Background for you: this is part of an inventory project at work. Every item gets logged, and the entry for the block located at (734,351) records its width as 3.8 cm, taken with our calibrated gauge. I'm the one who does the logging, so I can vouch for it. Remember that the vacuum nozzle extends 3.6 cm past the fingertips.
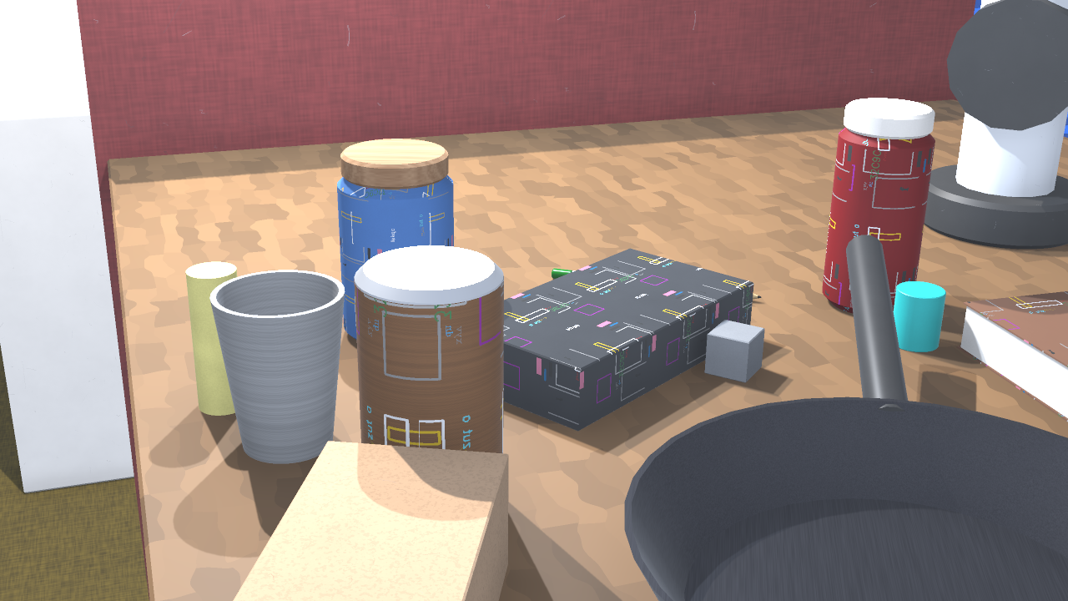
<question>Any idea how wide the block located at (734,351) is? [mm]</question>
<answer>38 mm.</answer>
